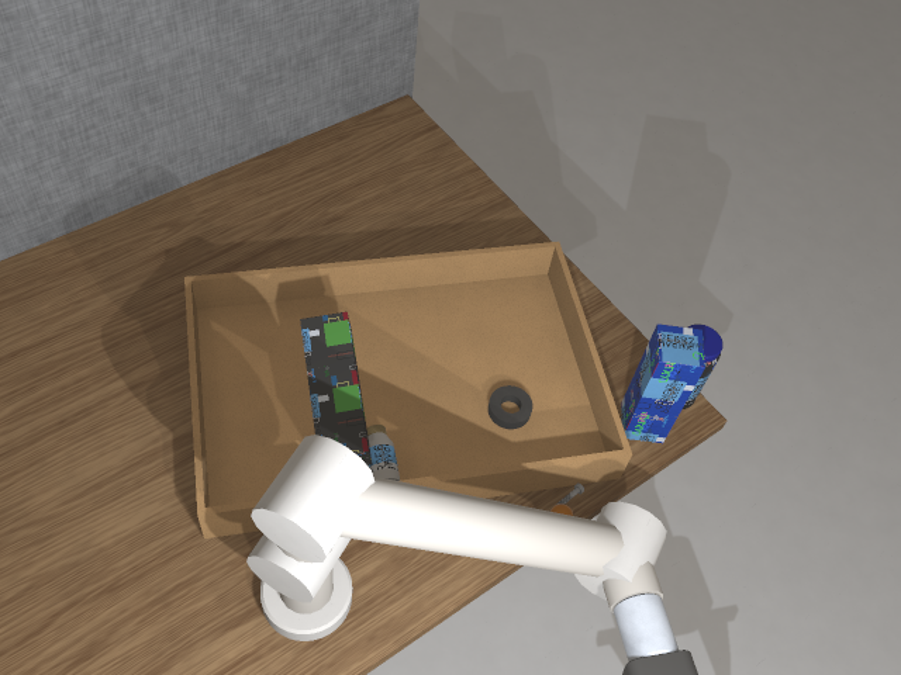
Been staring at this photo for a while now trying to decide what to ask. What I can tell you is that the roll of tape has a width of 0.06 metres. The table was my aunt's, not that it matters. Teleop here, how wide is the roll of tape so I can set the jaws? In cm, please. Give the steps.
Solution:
True size ~ 6.0 cm (as stated)
So the width is 6.0 cm.
